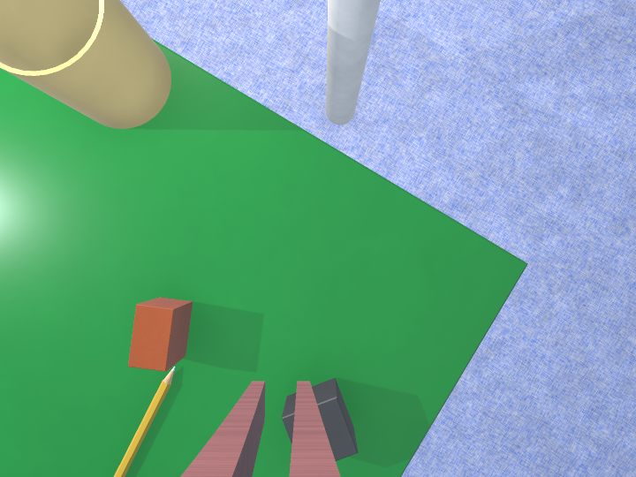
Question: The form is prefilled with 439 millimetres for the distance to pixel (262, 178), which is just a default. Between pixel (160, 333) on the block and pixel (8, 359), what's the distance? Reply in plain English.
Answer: Going straight from pixel (160, 333) on the block to pixel (8, 359) covers 164 millimetres.

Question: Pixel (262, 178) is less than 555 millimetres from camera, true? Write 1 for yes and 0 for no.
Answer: 1

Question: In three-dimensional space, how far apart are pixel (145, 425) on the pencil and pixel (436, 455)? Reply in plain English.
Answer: Taking depth into account, pixel (145, 425) on the pencil and pixel (436, 455) are 1109 millimetres apart.

